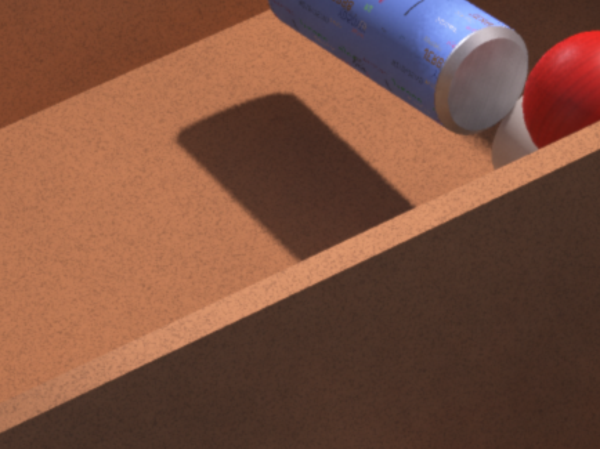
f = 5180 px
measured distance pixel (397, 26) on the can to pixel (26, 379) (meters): 0.23
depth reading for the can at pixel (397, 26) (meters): 2.32
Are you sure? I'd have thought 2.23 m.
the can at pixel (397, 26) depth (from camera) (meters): 2.32
